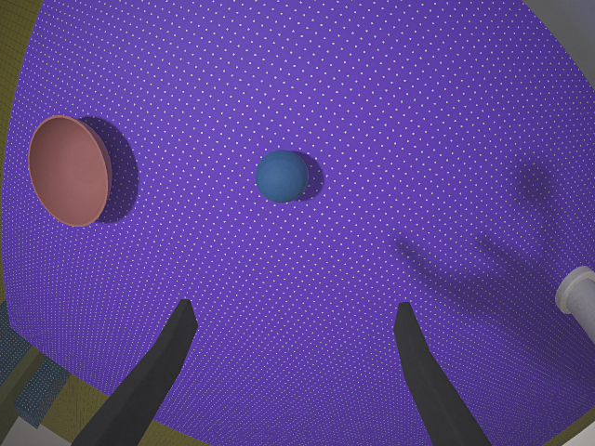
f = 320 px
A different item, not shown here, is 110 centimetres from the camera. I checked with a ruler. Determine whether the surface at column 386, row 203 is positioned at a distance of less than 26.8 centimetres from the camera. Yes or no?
no
